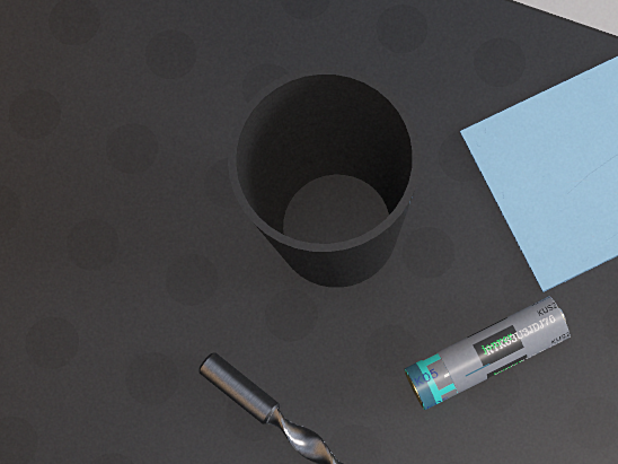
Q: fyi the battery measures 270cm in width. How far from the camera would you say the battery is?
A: 94.6cm
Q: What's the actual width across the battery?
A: That 270cm doesn't fit this picture. I'd estimate 1.7cm.
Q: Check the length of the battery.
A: 6.6cm
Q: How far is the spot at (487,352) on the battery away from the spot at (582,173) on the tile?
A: 8.8cm
